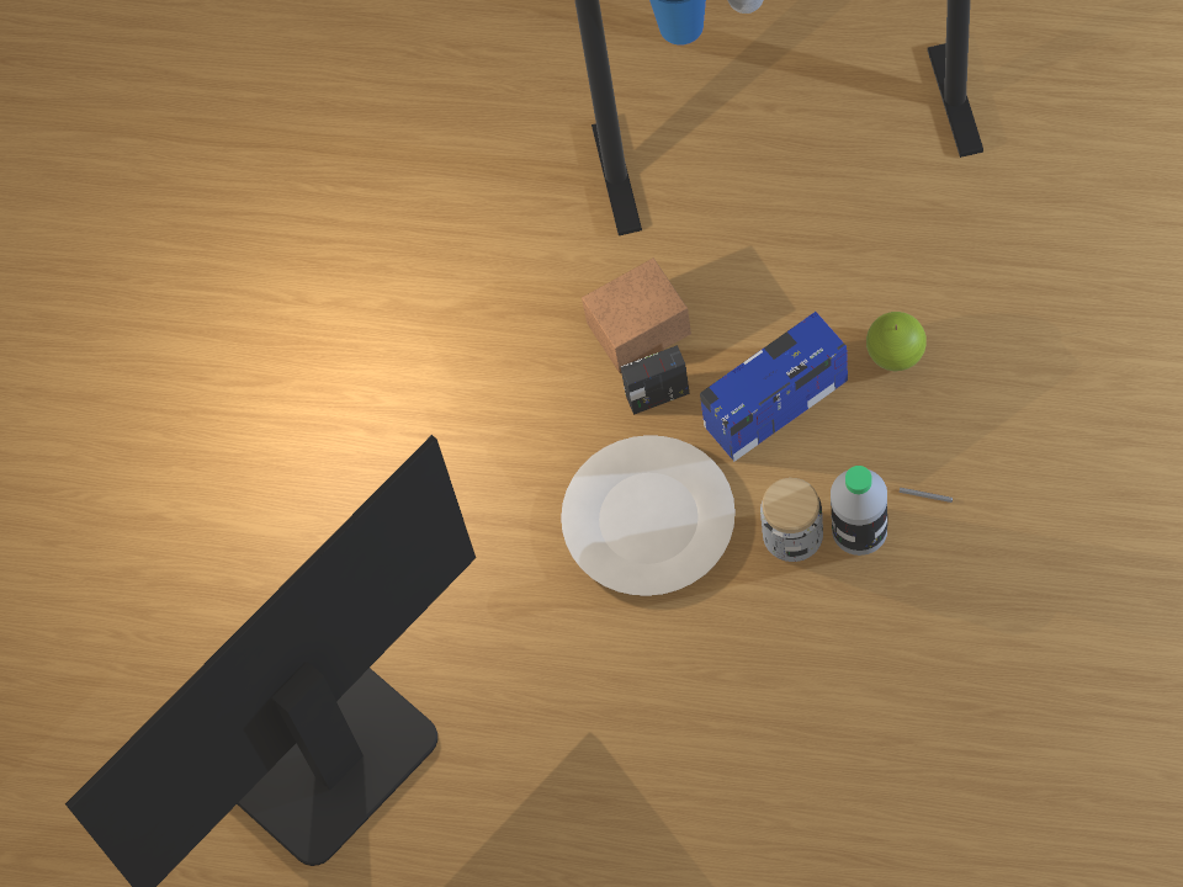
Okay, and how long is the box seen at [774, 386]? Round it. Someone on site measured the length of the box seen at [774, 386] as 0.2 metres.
0.2 metres.
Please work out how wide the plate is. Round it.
0.2 metres.
